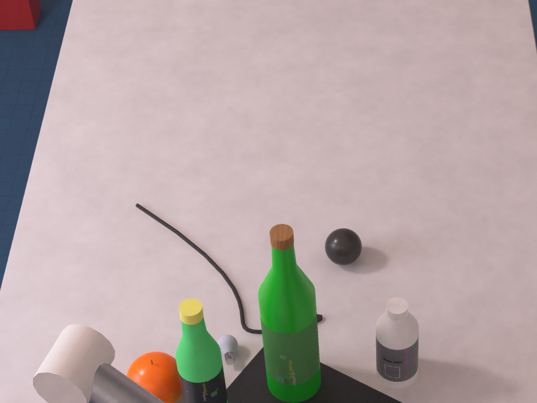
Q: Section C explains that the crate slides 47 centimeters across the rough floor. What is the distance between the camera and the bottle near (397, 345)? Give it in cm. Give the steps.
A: Real size ≈ 5.7 cm
Opposite edges: (376, 342), (418, 342)
Apparent size = 418 − 376 = 42 px
Focal length ≈ 1320 px
Distance = focal length × real size / apparent size = 1320 × 5.7 / 42 = 179.1 cm
